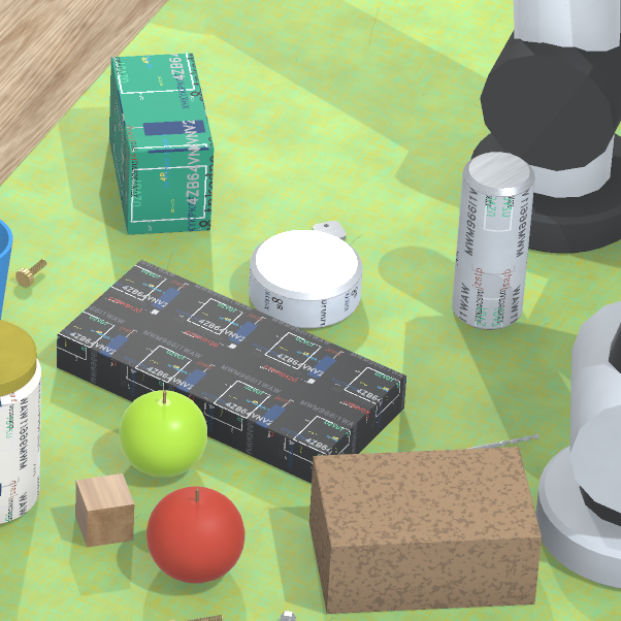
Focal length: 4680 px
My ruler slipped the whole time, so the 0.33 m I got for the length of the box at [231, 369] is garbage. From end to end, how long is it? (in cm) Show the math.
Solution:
Depth: about 345.3 cm
Opposite edges: (85, 309), (375, 436)
Size in the image = sqrt((375 - 85)^2 + (436 - 309)^2) = 317 px
Real size = depth * size in the image / focal length = 345.3 * 317 / 4680 = 23.4 cm
